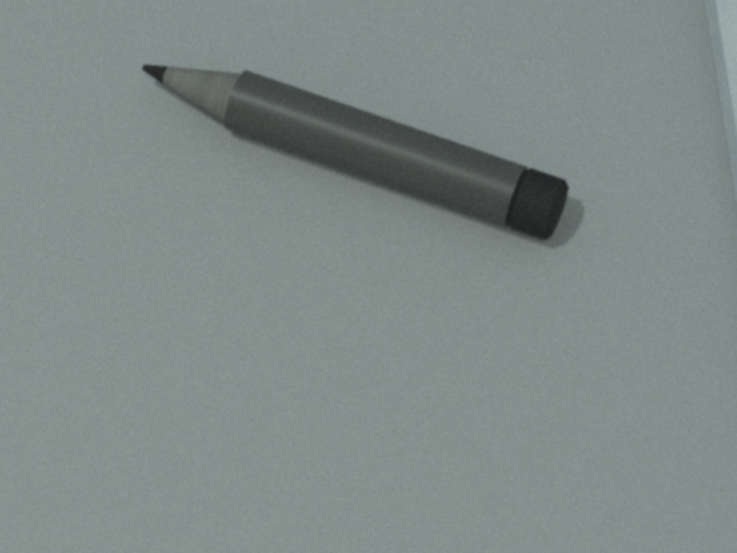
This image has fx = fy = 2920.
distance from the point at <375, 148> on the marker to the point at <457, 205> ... 0.8 inches
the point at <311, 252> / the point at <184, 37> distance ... 2.4 inches
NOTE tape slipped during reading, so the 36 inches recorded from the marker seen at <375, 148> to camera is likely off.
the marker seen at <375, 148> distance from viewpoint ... 23.5 inches
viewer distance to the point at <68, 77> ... 24.3 inches
